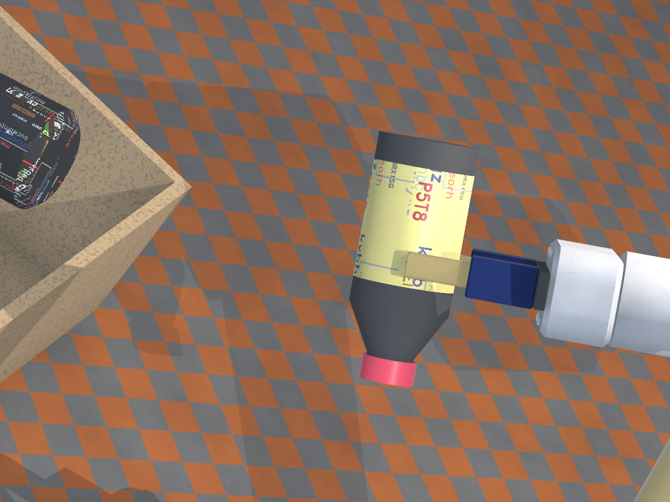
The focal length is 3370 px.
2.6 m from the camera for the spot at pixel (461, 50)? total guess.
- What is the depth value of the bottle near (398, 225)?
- 1.81 m
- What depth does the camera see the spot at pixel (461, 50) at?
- 2.53 m
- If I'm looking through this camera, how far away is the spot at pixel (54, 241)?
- 2.08 m
